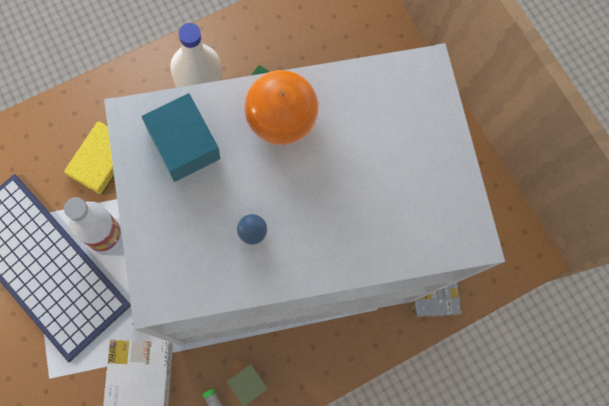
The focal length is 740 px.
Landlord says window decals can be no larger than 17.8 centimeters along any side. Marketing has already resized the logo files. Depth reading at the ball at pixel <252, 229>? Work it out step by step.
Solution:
Actual span ~ 3.0 cm
Opposite edges: (241, 239), (262, 218)
Span in pixels = sqrt((262 - 241)**2 + (239 - 218)**2) = 30 px
Distance from the camera = focal length * actual span / span in pixels = 740 * 3.0 / 30 = 74.0 cm
